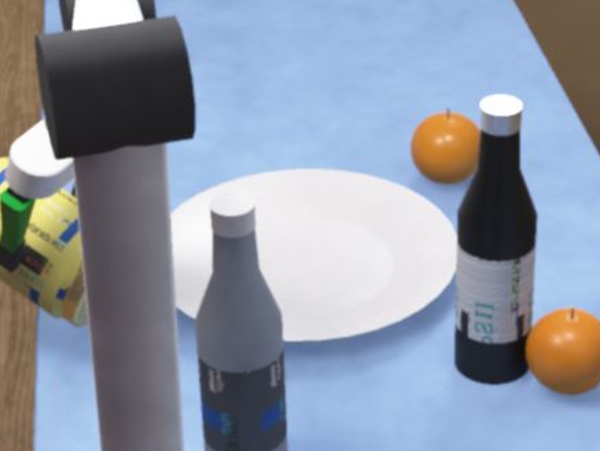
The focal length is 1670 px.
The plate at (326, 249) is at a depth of 1.47 m.
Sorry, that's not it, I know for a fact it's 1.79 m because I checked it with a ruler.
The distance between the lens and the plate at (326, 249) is 1.79 m.
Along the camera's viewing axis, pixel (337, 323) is 1.66 m out.
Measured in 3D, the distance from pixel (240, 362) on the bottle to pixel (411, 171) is 0.6 m.
